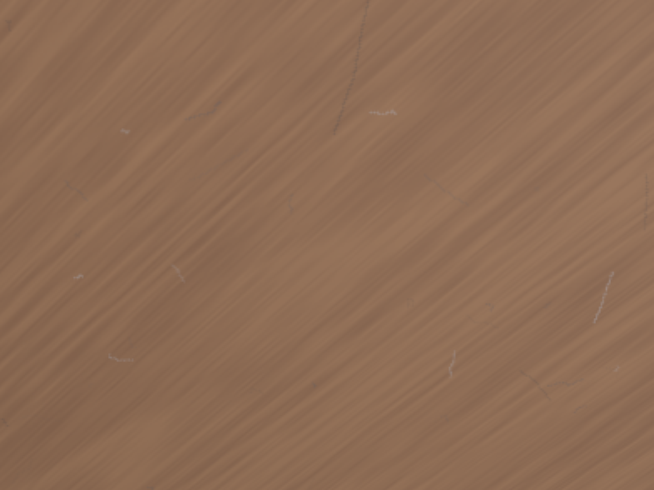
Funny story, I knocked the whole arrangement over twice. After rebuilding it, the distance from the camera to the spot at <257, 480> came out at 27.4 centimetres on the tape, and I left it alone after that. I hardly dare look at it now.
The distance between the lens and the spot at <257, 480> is 27.4 centimetres.
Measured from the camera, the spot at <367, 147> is 22 centimetres away.
